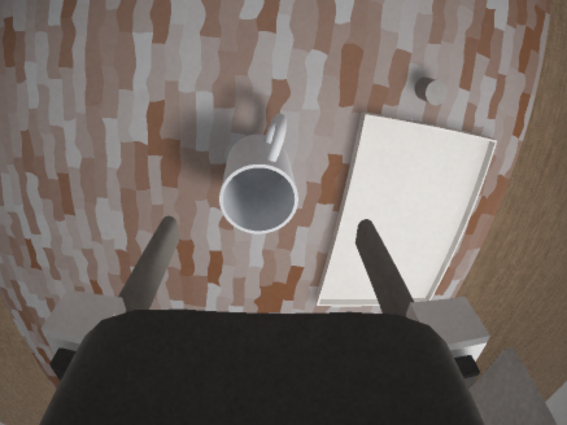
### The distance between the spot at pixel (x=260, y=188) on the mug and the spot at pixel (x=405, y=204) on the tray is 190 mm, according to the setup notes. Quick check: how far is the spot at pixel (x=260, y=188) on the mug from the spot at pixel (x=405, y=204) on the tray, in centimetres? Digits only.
19

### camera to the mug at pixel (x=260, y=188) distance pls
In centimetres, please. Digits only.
37.9

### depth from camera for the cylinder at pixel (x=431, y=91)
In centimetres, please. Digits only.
31

